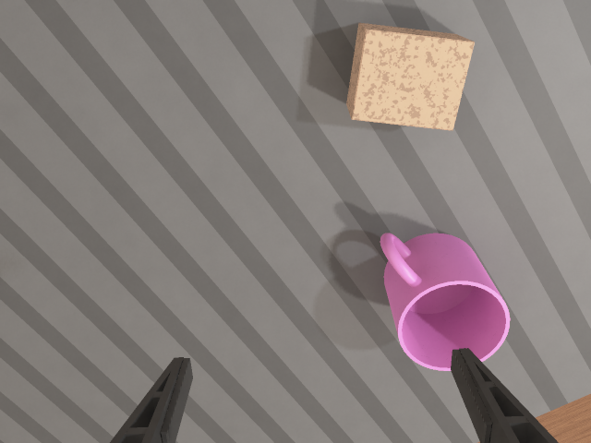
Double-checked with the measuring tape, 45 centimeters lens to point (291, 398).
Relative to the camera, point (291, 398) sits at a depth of 45 centimeters.
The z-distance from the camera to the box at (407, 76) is 29.2 centimeters.
